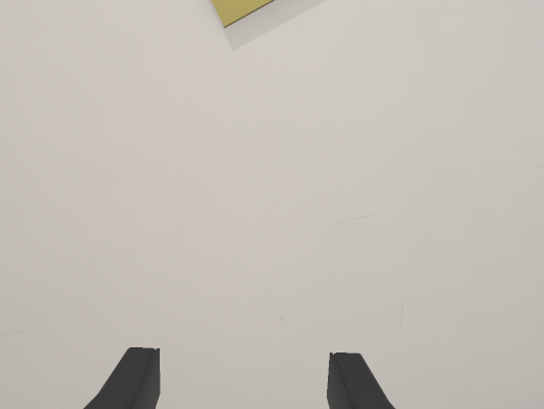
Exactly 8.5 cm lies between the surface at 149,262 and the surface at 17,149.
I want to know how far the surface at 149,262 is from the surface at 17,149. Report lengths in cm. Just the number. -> 8.5
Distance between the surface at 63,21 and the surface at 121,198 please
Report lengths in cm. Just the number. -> 8.5
